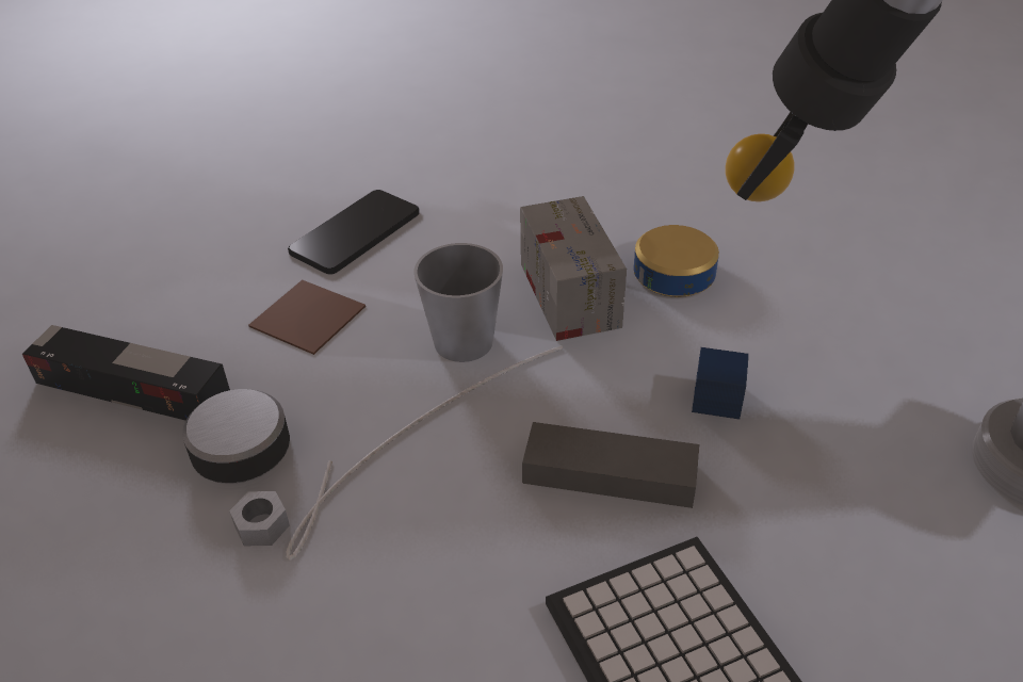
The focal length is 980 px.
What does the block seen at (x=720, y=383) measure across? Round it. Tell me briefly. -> For the block seen at (x=720, y=383), the width is 4 centimeters.
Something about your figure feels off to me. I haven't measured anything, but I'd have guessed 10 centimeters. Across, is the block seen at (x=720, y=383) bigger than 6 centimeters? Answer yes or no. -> No
